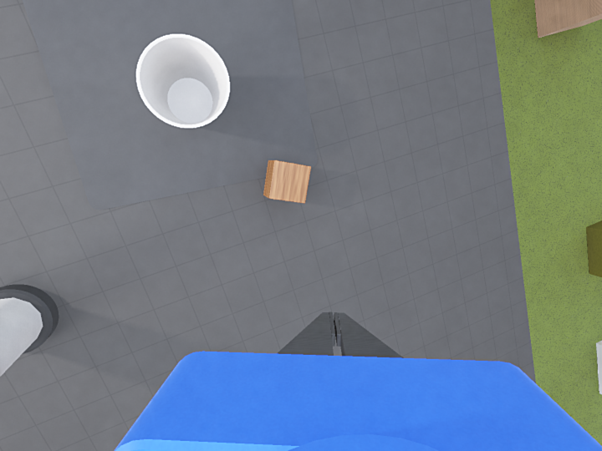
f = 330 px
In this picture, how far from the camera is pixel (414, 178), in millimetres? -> 559 millimeters.
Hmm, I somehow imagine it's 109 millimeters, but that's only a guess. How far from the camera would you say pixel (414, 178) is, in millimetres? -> 559 millimeters.
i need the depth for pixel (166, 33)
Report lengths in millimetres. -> 427 millimeters.
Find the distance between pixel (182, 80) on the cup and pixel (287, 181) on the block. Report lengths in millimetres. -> 190 millimeters.
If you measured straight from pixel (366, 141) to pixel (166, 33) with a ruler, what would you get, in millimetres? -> 314 millimeters.
